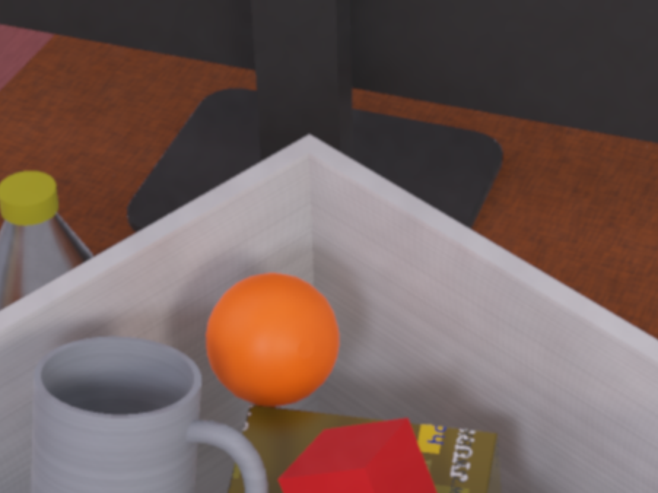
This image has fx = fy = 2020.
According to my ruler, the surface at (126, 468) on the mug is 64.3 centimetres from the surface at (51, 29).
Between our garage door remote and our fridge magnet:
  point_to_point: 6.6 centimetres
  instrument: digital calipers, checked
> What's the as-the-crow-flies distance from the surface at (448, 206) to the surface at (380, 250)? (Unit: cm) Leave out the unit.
37.5
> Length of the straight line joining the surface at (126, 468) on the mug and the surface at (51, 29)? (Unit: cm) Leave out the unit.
64.3
